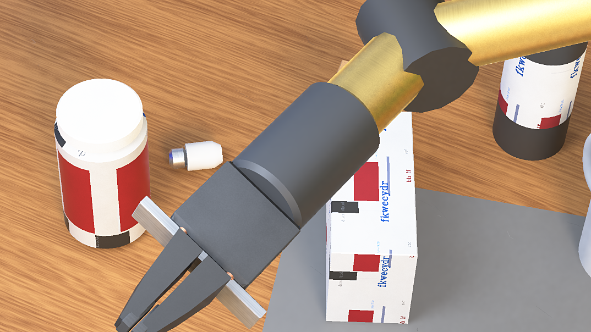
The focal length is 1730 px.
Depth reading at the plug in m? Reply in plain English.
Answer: I'd estimate 1.39 metres.
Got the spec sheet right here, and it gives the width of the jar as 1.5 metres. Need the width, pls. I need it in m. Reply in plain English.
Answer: About 0.07 metres, going by the photo. Is 1.5 metres a typo?
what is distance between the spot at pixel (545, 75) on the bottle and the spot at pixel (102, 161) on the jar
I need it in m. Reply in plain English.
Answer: I get 0.35 metres.
